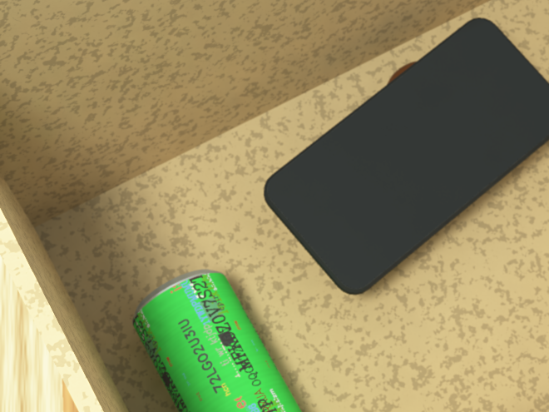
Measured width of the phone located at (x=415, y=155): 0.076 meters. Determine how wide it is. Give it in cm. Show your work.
True size = 7.6 cm, as given
So the width is 7.6 cm.
